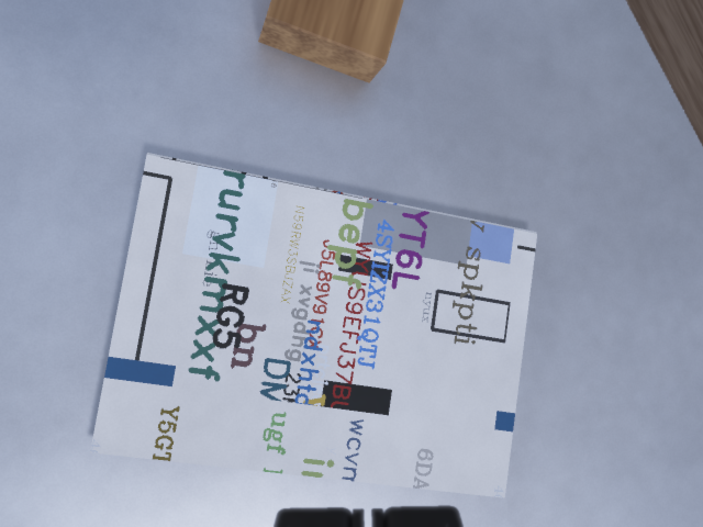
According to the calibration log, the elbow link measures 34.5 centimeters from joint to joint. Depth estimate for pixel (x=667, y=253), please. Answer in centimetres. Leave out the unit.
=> 37.2
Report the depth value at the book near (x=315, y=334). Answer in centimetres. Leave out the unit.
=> 31.6
